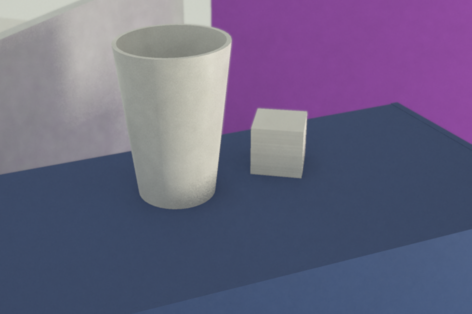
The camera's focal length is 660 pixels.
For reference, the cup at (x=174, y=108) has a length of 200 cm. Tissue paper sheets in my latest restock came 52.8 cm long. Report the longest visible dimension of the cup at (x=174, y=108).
I think there's been a mix-up: it looks like 12.8 cm, not 200 cm.
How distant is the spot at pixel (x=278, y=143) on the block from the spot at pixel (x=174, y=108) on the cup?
~10.3 cm
